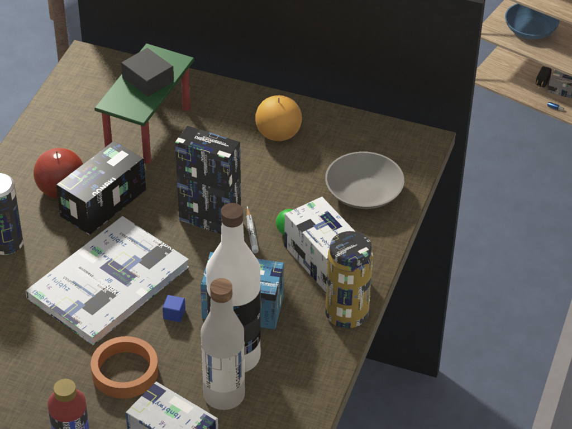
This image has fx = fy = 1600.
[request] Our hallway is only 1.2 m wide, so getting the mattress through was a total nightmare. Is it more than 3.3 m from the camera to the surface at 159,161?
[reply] no
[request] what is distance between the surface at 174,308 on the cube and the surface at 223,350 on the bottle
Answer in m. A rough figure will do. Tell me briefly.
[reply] That's roughly 0.2 m.
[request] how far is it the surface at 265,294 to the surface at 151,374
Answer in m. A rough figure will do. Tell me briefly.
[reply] Roughly 0.2 m in a straight line.
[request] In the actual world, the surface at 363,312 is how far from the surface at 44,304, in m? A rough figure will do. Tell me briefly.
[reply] Close to 0.5 m.
